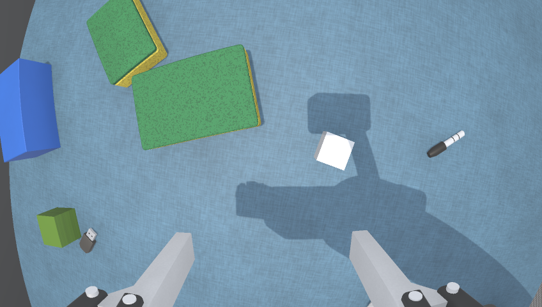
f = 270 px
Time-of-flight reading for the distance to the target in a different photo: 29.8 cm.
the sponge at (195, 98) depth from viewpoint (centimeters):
22.2
